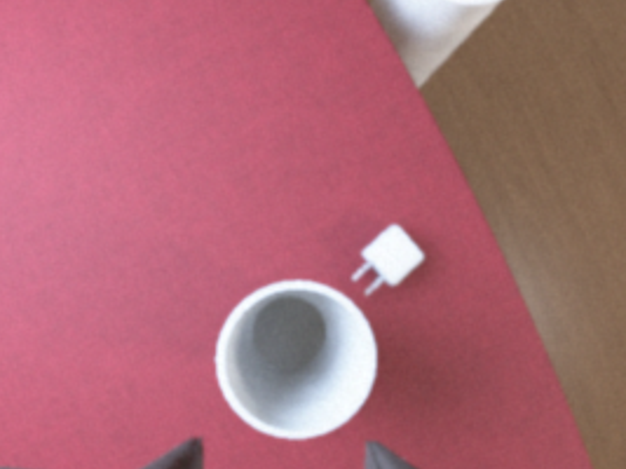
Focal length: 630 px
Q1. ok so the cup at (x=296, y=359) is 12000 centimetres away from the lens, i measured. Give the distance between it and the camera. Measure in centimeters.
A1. About 41.4 centimetres, going by the photo. Is 12000 centimetres a typo?

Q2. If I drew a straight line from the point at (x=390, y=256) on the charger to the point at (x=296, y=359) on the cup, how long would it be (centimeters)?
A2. Approximately 9.3 centimetres.

